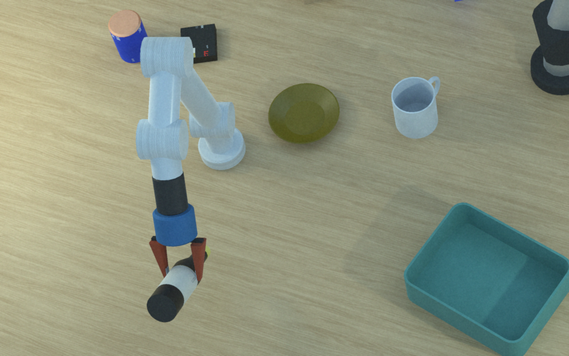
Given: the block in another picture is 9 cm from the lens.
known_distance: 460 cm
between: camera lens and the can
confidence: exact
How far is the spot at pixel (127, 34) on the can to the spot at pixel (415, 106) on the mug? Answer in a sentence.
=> The straight-line distance between the spot at pixel (127, 34) on the can and the spot at pixel (415, 106) on the mug is 90 cm.
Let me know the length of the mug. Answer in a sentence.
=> The true length of the mug, not its pixel size, is 18 cm.
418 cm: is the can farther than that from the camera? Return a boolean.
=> true
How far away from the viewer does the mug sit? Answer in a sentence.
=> The distance between the lens and the mug is 448 cm.
